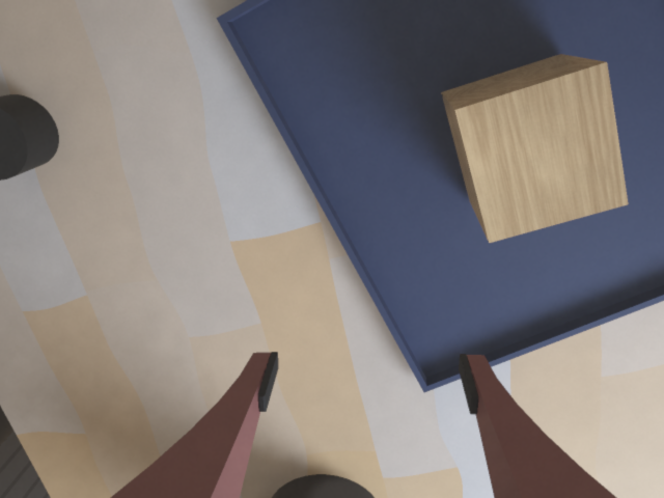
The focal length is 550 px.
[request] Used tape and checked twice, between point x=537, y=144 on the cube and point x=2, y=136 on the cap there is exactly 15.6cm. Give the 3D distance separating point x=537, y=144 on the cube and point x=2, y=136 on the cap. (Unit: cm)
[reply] 15.6cm
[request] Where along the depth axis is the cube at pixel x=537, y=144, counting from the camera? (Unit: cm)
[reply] approx. 13.6cm
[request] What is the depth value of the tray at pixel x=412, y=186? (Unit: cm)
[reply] approx. 18.2cm
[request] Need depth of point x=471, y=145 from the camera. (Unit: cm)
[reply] approx. 13.8cm
